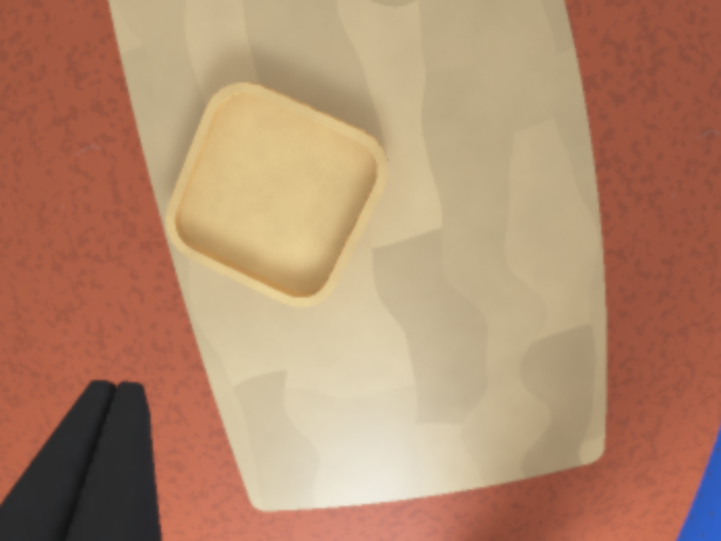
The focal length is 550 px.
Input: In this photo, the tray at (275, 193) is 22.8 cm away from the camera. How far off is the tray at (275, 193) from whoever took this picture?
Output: 22.8 cm.
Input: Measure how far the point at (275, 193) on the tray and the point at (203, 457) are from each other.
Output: About 15.3 cm.
